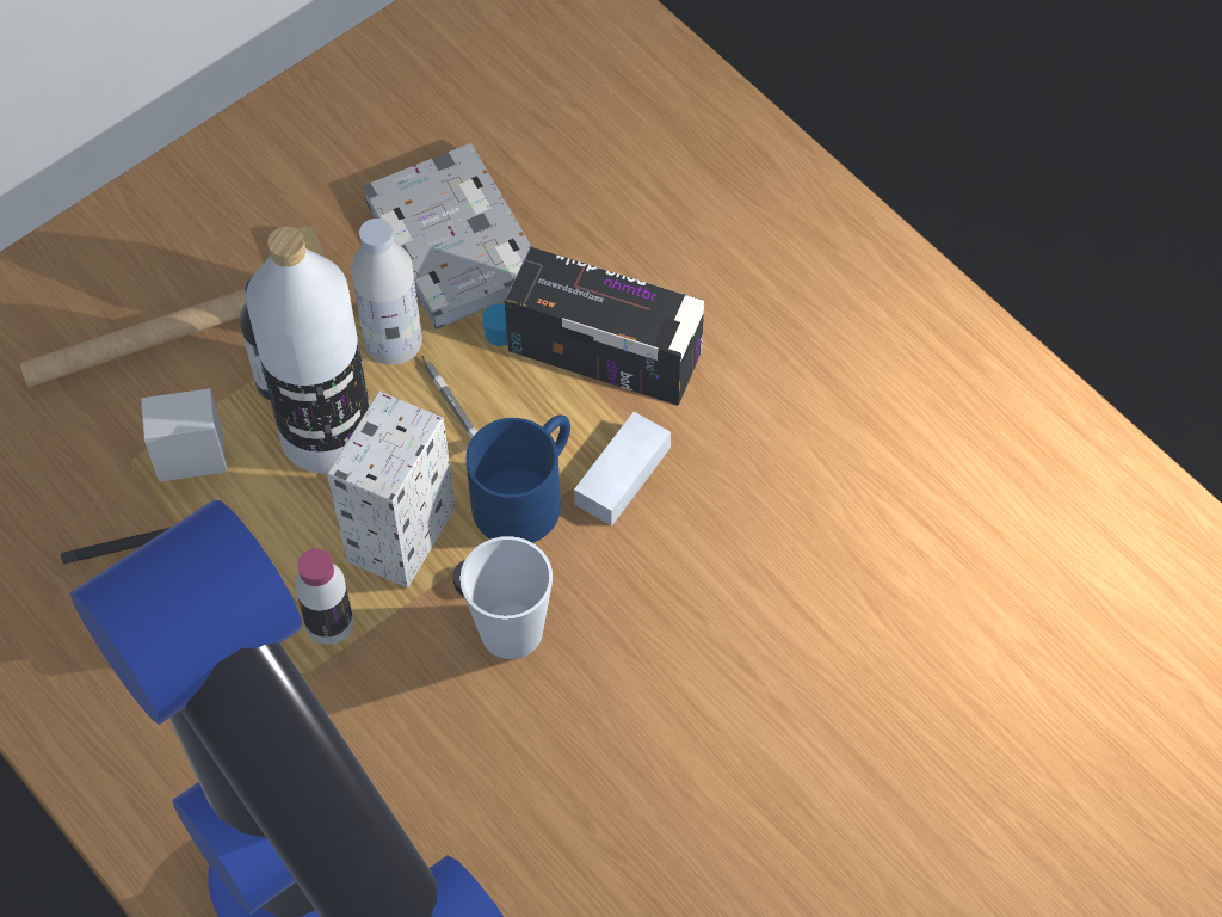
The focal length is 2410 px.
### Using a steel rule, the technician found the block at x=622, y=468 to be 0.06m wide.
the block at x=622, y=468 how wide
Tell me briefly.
The span of the block at x=622, y=468 from edge to edge is 0.06m.

